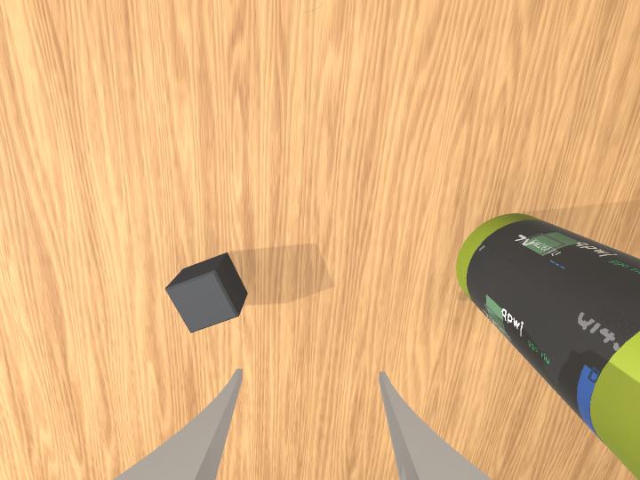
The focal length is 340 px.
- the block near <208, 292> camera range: 0.178 m
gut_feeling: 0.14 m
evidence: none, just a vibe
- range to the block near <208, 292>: 0.178 m
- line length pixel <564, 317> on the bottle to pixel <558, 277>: 0.019 m
